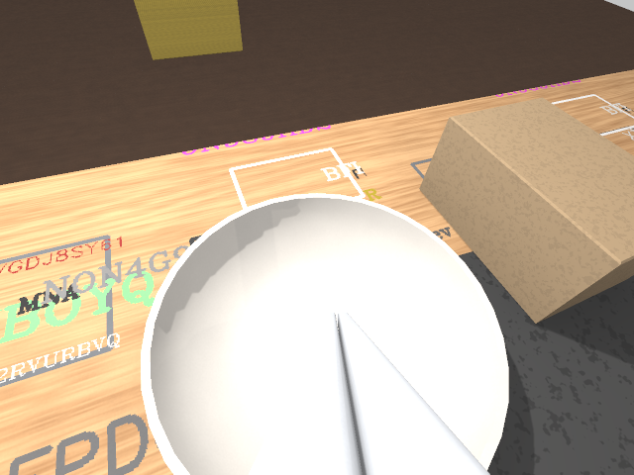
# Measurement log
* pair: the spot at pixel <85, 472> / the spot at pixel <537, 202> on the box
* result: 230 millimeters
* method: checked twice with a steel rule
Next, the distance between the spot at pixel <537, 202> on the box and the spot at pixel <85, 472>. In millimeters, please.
The spot at pixel <537, 202> on the box and the spot at pixel <85, 472> are 230 millimeters apart.
